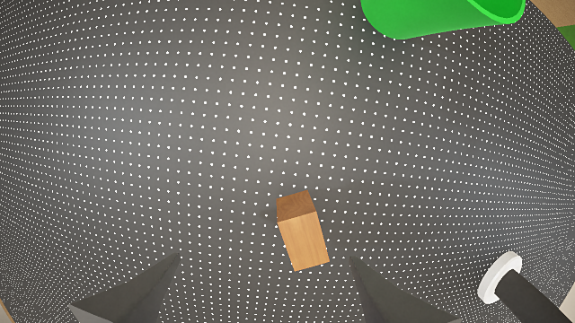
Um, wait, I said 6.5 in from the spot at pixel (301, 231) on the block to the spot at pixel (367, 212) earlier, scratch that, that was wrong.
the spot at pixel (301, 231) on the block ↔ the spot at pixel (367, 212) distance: 3 in
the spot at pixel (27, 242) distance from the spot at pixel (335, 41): 18.7 in
